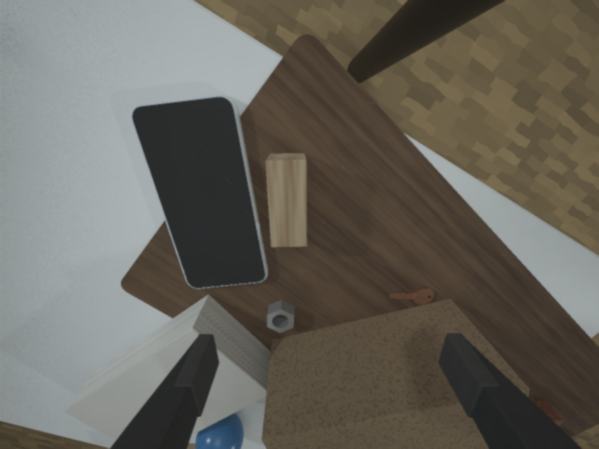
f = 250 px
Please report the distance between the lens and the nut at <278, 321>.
25.1 centimetres

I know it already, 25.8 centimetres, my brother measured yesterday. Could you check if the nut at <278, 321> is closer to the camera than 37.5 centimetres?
yes

